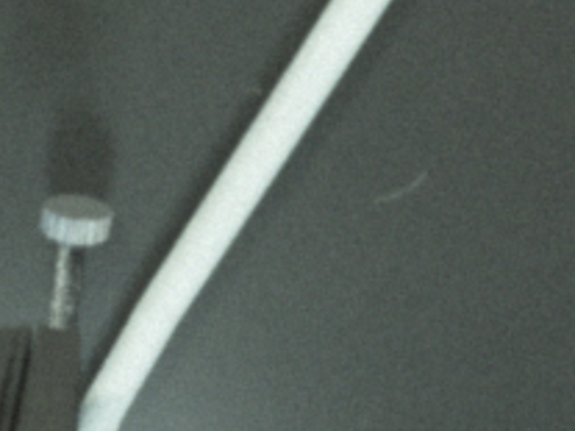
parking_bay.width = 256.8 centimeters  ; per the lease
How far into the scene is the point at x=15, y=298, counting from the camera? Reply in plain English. The z-distance from the camera to the point at x=15, y=298 is 11.7 centimeters.
